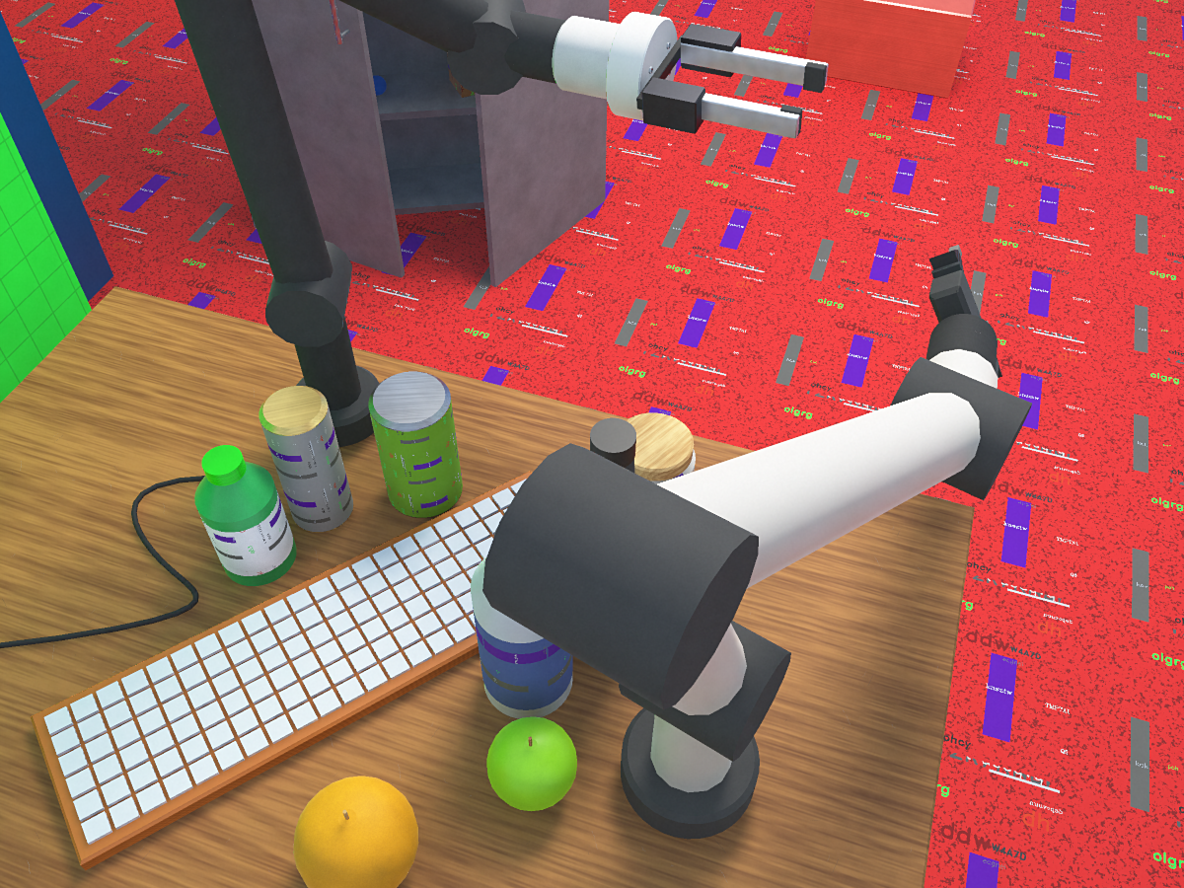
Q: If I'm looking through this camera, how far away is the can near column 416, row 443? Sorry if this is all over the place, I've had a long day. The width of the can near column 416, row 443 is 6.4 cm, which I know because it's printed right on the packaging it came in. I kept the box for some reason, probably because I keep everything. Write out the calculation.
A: Physical size = 6.4 cm, as given
Edge pixels: (378, 450), (456, 439)
Apparent size = sqrt((456 - 378)^2 + (450 - 439)^2) = 79 px
Focal length: about 1060 px
Distance from the camera = focal length * physical size / apparent size = 1060 * 6.4 / 79 = 85.9 cm
